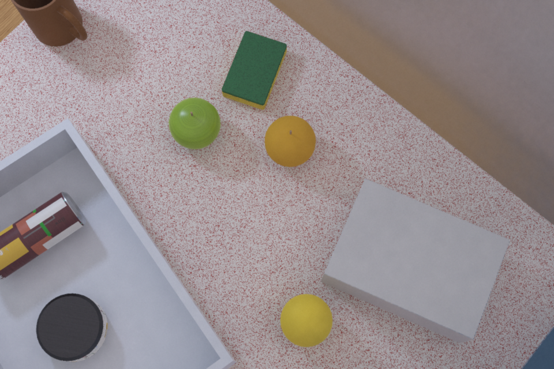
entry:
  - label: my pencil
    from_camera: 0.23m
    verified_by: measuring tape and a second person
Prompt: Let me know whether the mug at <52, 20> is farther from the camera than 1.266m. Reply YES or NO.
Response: NO

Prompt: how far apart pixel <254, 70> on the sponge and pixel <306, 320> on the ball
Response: 0.359m

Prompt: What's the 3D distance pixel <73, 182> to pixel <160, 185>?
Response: 0.121m

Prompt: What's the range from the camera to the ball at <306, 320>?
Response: 0.922m

